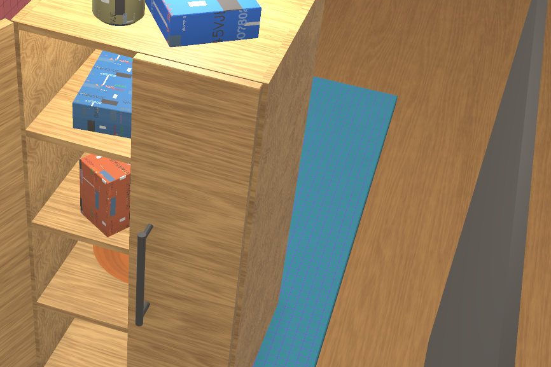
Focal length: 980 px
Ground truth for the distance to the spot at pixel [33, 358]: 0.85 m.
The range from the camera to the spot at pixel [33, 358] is 0.85 m.
